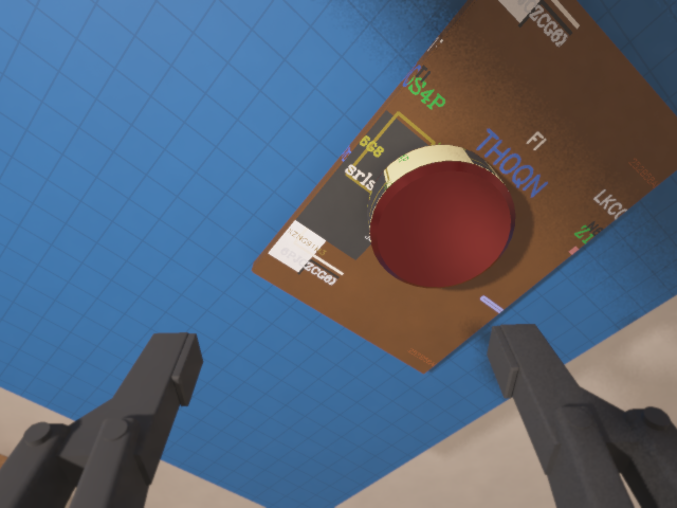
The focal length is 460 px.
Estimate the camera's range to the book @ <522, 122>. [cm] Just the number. 26.4
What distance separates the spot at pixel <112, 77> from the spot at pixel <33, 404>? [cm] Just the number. 140.1
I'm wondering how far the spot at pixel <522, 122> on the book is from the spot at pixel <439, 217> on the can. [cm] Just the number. 7.5
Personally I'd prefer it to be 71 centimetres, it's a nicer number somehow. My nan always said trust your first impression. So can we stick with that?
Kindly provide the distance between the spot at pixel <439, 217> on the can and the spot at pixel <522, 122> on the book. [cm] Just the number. 7.5
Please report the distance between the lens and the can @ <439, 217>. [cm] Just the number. 25.8
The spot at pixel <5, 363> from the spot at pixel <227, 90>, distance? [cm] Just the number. 30.6
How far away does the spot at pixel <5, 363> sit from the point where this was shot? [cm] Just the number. 38.3
